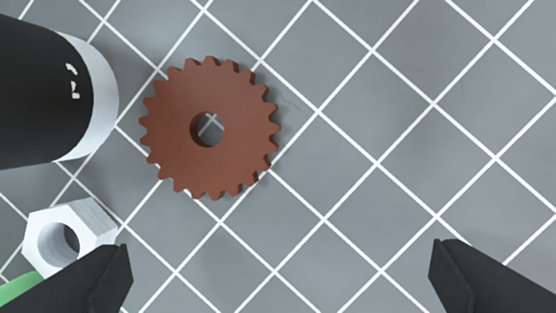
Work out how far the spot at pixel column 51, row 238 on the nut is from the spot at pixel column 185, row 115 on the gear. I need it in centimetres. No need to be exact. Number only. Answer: 7
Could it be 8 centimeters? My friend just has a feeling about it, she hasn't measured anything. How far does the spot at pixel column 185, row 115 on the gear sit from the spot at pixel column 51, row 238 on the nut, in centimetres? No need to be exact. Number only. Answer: 7
